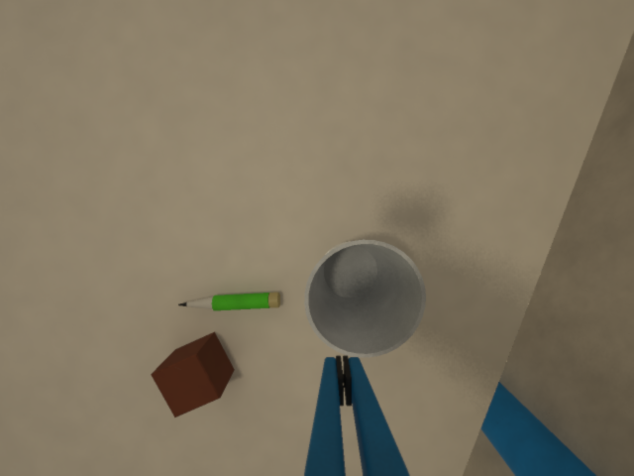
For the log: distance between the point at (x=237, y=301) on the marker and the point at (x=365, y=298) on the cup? approximately 13 cm
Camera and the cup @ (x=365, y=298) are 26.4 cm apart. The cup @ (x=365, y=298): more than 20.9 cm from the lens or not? yes
